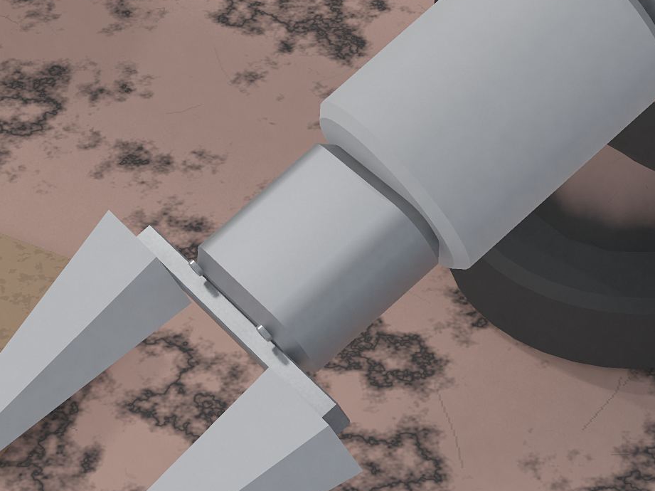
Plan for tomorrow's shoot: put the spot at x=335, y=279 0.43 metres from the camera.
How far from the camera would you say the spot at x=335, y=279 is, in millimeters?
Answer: 519 millimetres or so.
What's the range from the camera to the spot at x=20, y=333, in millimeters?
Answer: The camera is 557 millimetres from the spot at x=20, y=333.
